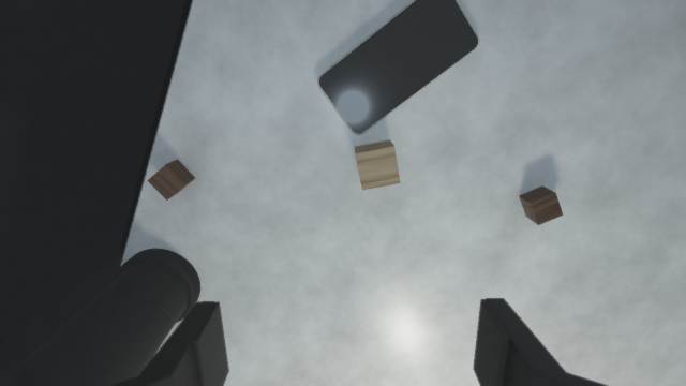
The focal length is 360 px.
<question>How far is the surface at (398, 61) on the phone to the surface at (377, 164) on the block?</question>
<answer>10 centimeters</answer>
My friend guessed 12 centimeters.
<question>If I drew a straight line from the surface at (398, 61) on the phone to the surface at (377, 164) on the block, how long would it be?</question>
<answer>10 centimeters</answer>
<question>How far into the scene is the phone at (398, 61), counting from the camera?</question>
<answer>34.5 centimeters</answer>
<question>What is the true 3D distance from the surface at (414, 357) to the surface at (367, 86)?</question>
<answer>33.1 centimeters</answer>
